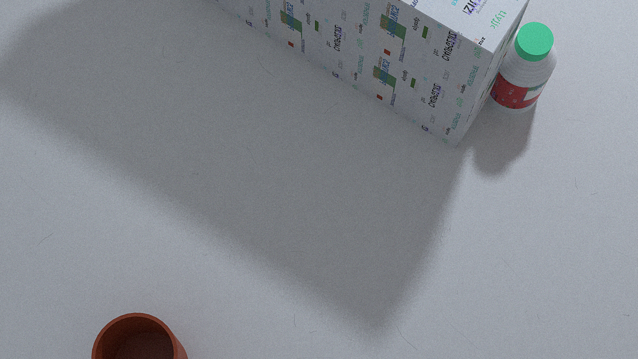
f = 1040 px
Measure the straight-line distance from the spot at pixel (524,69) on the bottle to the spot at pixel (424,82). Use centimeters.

8.8 cm

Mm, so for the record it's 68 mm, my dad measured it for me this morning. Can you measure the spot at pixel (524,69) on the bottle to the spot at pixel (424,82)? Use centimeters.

6.8 cm

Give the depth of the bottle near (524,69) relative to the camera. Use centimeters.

67.1 cm

